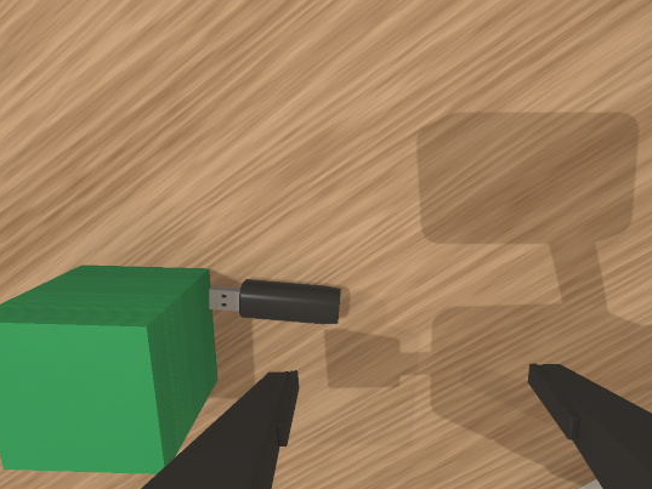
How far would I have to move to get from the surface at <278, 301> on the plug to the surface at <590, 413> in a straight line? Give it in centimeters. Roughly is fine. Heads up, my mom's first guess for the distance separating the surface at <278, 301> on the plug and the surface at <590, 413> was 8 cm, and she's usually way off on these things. 10 cm
